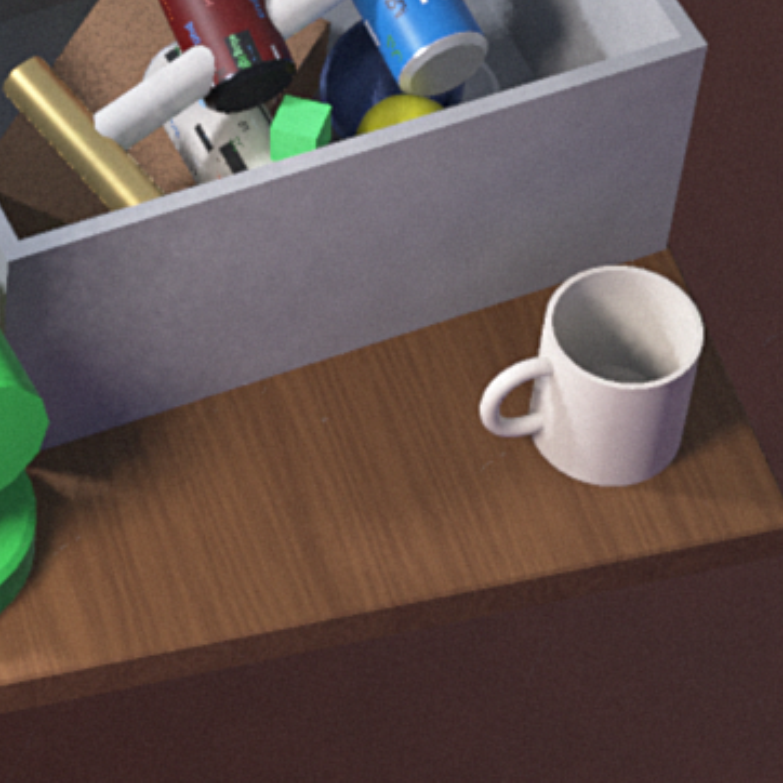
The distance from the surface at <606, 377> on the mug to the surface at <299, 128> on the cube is 22 centimeters.
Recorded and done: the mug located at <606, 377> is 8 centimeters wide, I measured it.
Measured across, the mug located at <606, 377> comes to 8 centimeters.
